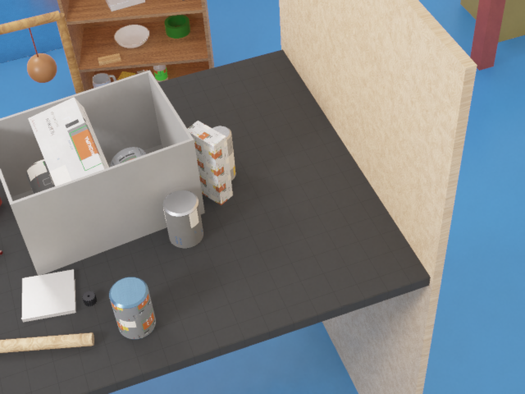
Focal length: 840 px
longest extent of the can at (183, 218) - 0.12 m
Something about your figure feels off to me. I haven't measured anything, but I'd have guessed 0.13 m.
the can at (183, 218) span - 0.12 m
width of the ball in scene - 0.06 m
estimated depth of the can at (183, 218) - 1.73 m
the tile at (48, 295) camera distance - 1.72 m
